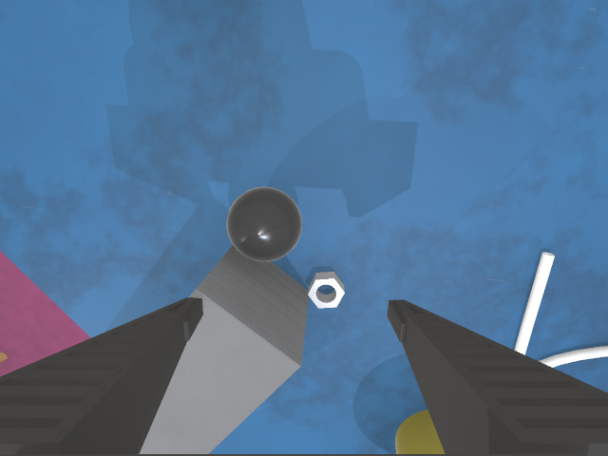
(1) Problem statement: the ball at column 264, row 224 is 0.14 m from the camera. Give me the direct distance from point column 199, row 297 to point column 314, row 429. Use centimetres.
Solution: approx. 16.3 centimetres
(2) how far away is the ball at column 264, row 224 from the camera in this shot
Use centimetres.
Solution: 14 centimetres
